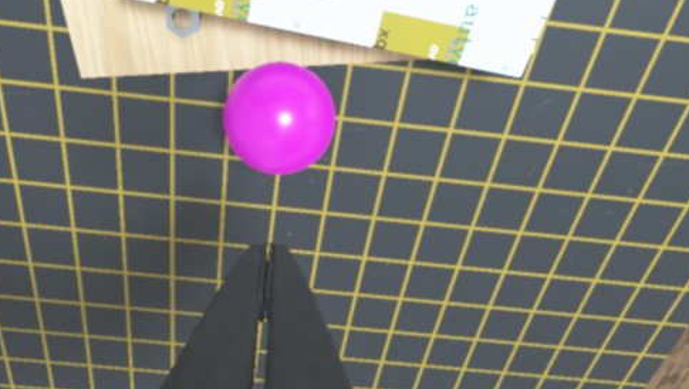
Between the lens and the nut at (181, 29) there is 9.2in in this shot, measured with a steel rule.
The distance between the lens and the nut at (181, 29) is 9.2in.
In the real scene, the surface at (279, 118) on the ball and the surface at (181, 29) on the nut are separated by 2.7in, point to point.
